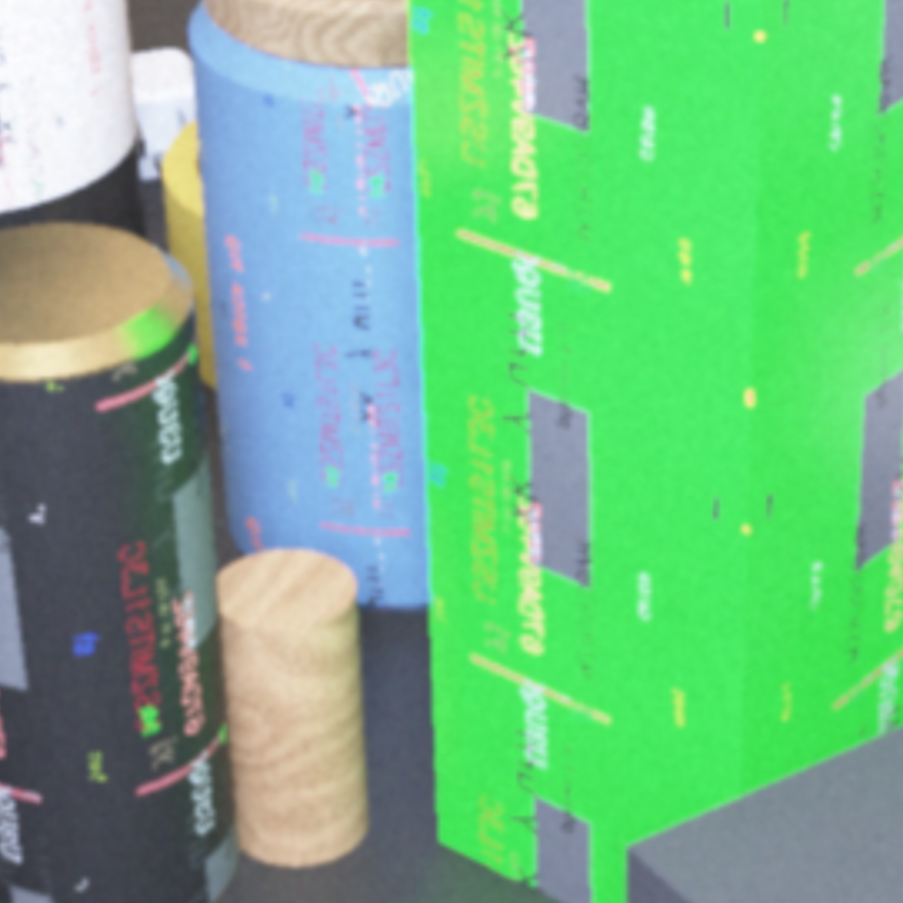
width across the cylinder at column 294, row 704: 25 millimetres
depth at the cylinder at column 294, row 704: 624 millimetres
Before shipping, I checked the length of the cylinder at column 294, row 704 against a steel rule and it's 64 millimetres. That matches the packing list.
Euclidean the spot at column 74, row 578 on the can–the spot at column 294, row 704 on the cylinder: 67 millimetres
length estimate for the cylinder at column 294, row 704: 64 millimetres
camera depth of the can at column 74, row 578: 576 millimetres
